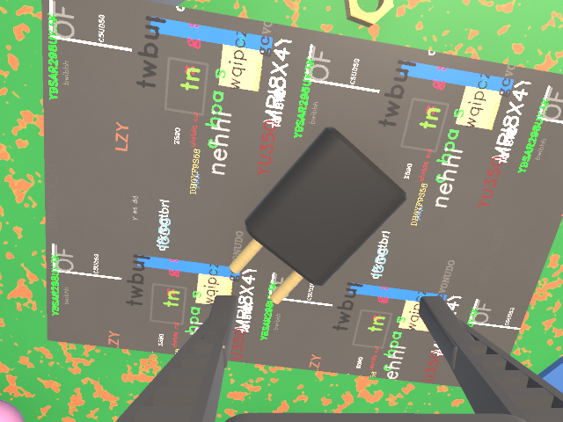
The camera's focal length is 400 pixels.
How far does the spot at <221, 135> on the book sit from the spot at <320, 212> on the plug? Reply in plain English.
I'd say 43 mm.
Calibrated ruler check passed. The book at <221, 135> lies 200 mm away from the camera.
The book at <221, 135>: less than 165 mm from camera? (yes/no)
no
